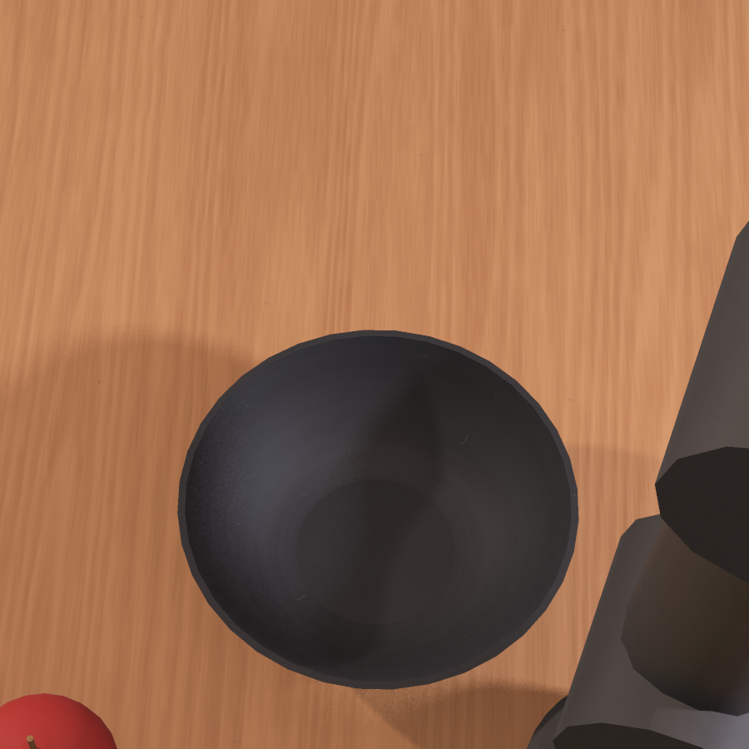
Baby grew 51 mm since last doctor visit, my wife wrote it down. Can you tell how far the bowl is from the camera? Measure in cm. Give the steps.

Actual size ~ 16.1 cm
Edges: (177, 510), (577, 510)
Apparent size = 577 - 177 = 400 px
Focal length ~ 2080 px
Depth = focal length * actual size / apparent size = 2080 * 16.1 / 400 = 83.7 cm
